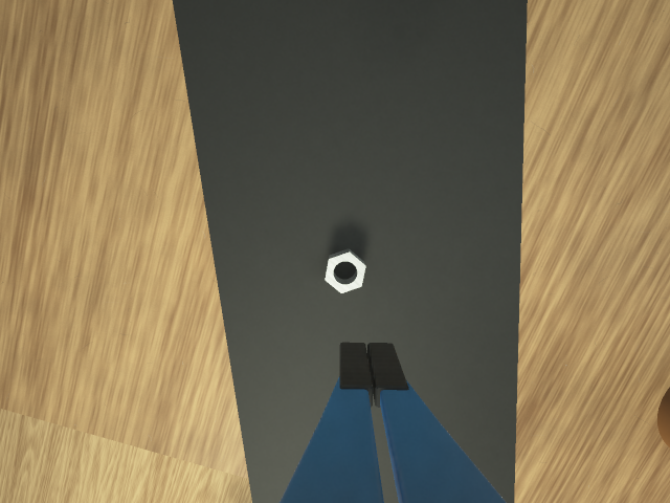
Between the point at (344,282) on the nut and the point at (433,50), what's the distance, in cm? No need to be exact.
16

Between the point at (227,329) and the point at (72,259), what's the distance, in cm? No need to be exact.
12

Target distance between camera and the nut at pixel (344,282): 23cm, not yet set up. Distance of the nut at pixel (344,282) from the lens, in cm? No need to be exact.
22

